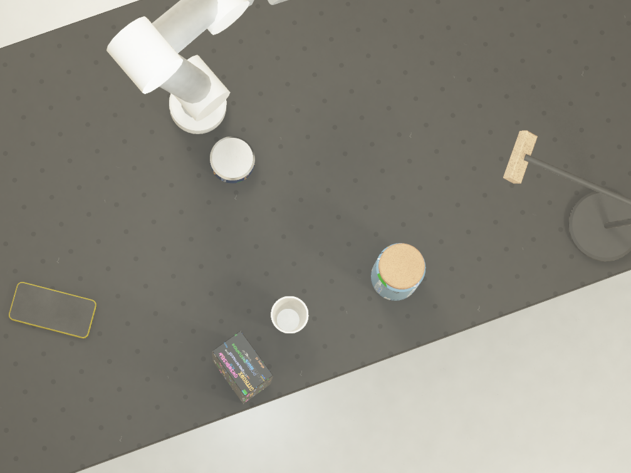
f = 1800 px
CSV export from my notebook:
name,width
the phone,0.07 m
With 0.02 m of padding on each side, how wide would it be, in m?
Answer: 0.11 m
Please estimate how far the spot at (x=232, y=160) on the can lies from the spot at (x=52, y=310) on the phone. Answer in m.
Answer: about 0.42 m
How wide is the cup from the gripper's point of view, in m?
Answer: about 0.07 m
